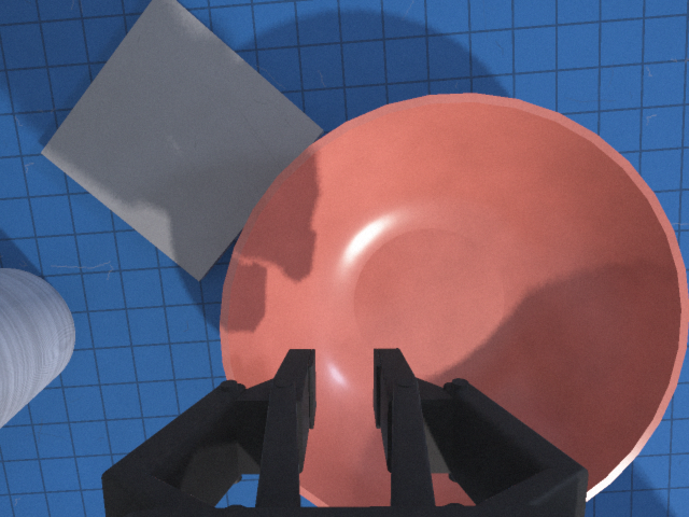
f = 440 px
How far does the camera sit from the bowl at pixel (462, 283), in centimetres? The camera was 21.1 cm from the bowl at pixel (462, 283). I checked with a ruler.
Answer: 21.1 centimeters.
